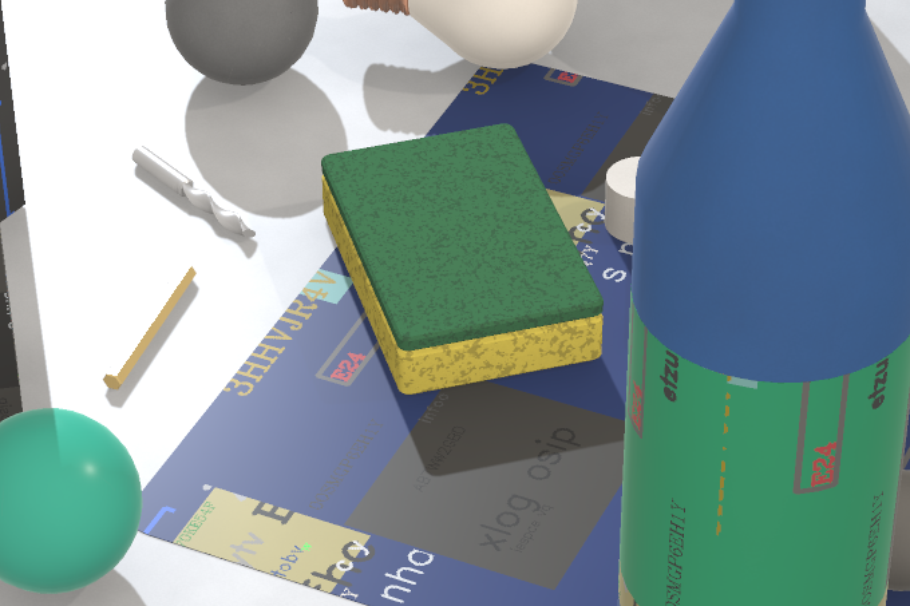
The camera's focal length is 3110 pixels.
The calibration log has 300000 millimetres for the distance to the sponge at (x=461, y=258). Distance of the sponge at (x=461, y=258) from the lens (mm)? I think there's been a mix-up: it looks like 1039 millimetres, not 300000 millimetres.
